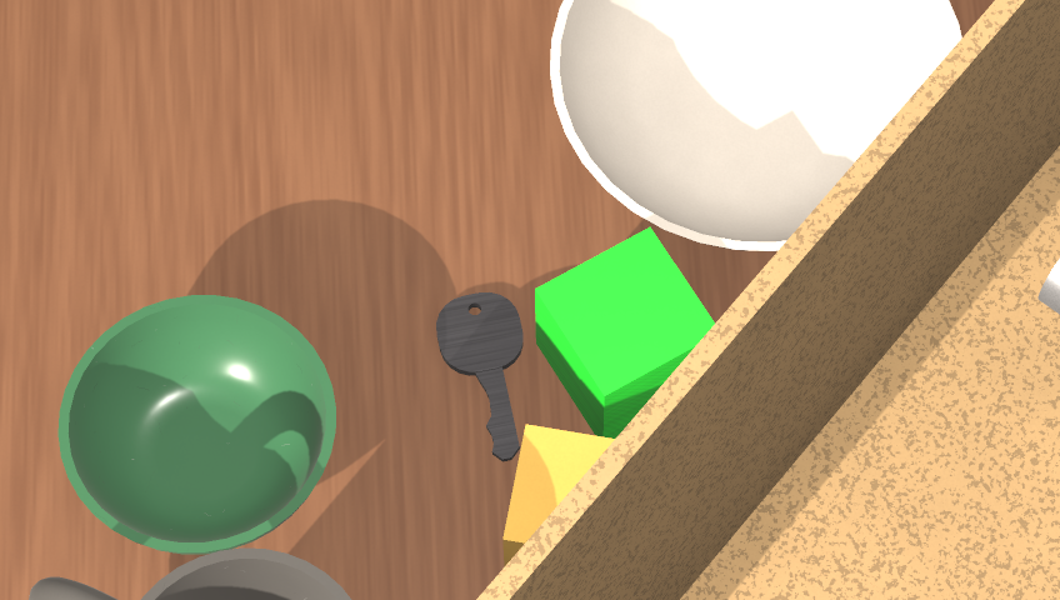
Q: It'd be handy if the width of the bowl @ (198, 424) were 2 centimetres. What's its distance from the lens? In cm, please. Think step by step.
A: True span: about 8.0 cm
Opposite edges: (101, 521), (294, 327)
Span in pixels = sqrt((294 - 101)^2 + (521 - 327)^2) = 274 px
Focal length: about 3020 px
Distance from the camera = focal length * true span / span in pixels = 3020 * 8.0 / 274 = 88.2 cm
